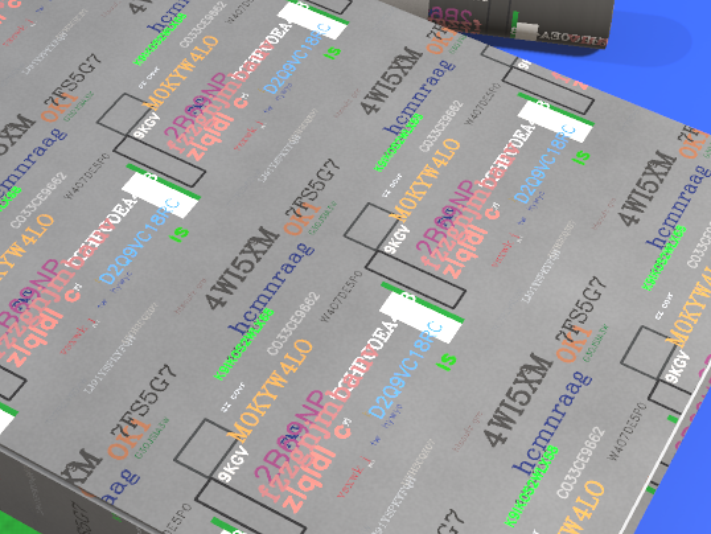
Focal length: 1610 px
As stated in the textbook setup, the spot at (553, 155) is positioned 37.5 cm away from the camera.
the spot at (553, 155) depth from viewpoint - 37.5 cm
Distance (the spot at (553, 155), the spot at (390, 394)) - 7.8 cm
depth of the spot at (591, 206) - 36.5 cm
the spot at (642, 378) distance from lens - 33.7 cm
